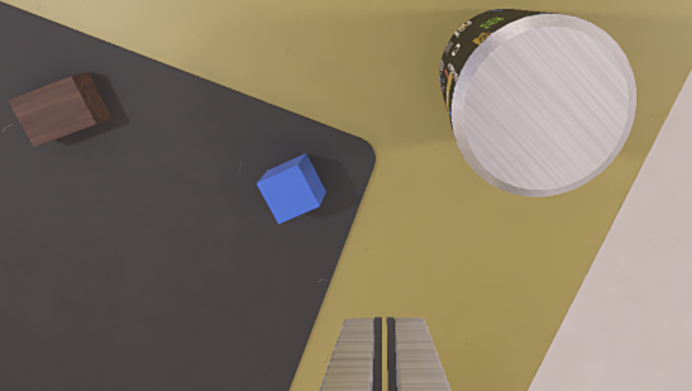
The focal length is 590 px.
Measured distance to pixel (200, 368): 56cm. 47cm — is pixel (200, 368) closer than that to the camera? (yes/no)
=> no
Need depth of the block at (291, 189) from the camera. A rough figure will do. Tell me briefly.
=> 45cm from the camera.
